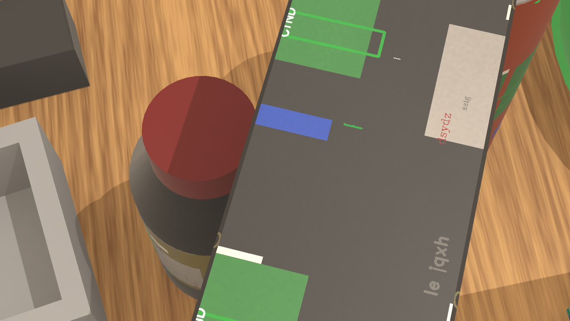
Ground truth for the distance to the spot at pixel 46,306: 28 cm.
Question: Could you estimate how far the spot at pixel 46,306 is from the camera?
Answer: 28 cm from the camera.

